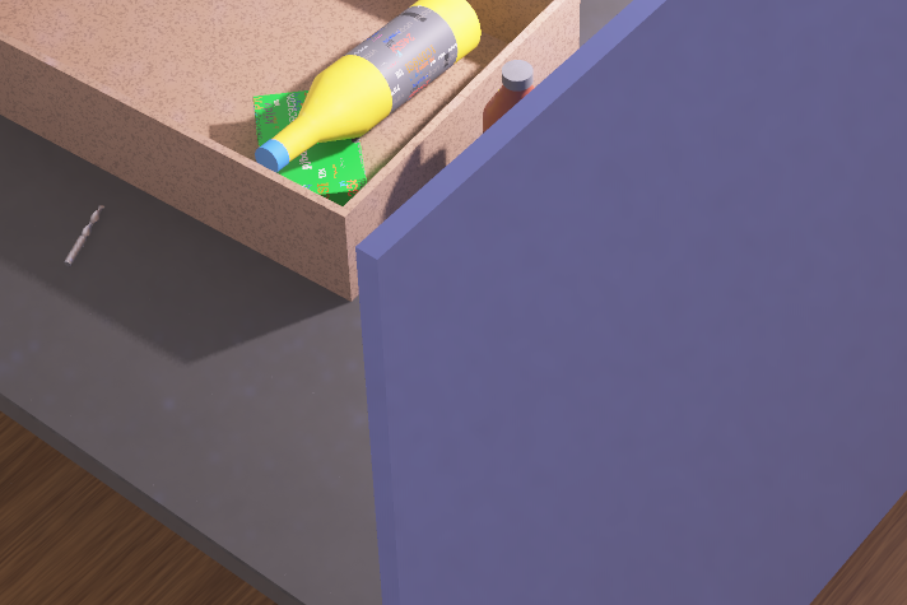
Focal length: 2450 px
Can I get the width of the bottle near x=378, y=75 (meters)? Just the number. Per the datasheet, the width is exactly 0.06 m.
0.06

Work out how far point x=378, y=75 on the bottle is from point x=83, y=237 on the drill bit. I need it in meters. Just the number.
0.27

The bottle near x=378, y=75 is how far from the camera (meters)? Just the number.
1.98

